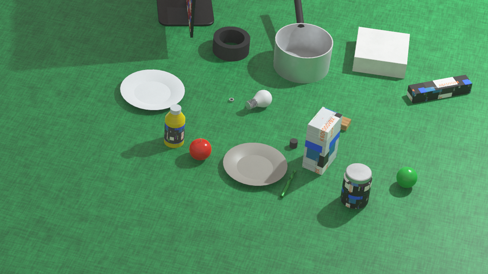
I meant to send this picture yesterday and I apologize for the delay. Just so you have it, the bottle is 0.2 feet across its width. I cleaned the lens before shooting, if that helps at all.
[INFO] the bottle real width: 0.2 feet
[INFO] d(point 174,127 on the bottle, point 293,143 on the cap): 1.2 feet
